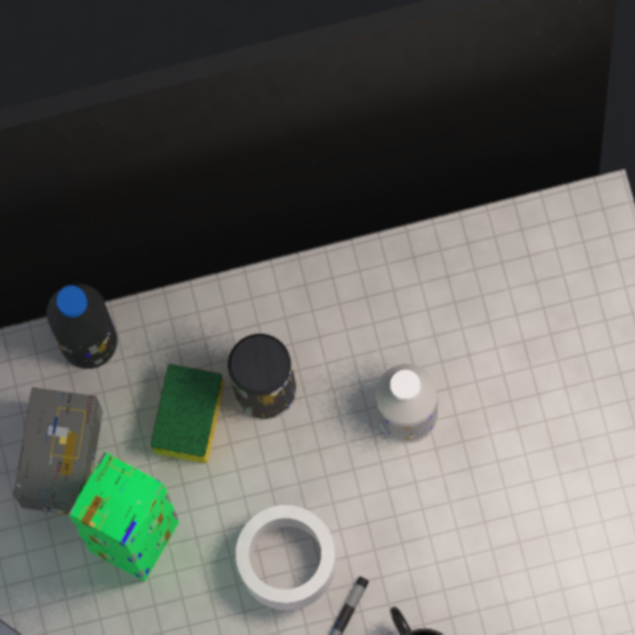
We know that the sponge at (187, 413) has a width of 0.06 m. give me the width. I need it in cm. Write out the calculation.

Actual span ≈ 6.0 cm (your figure)
No estimate is needed, so the answer is 6.0 cm.
